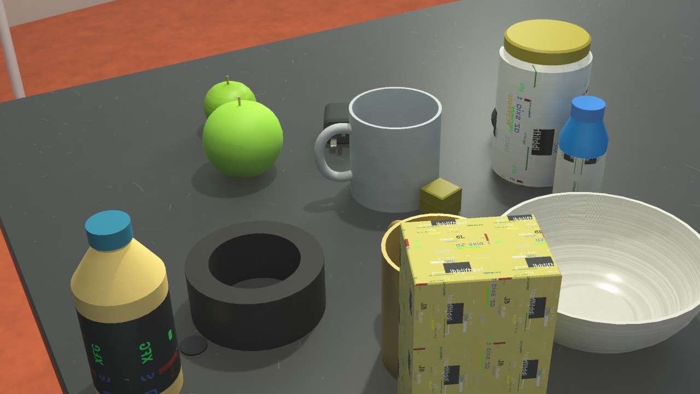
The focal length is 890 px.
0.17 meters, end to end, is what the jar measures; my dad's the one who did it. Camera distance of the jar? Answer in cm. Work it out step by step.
Physical size = 17.0 cm (given)
Edge pixels: (528, 188), (550, 19)
Apparent size = √((550 - 528)² + (188 - 19)²) = 170 px
Distance from the camera = focal length × physical size / apparent size = 890 × 17.0 / 170 = 89.0 cm
